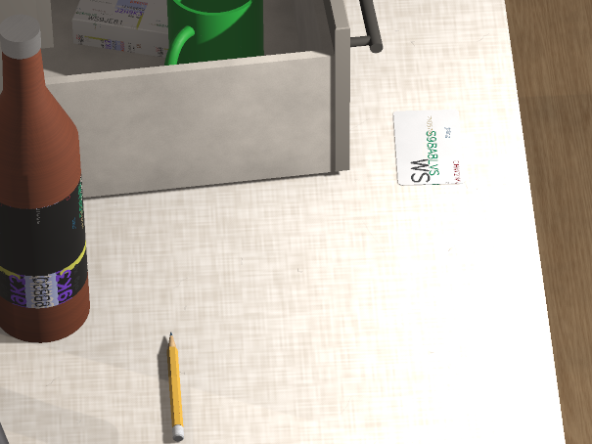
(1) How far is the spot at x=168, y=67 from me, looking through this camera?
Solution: 3.02 m
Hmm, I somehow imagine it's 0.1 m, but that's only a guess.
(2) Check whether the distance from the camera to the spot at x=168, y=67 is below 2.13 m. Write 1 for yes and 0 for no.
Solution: 0
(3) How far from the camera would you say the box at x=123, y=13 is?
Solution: 3.21 m
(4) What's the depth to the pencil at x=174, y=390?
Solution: 2.96 m
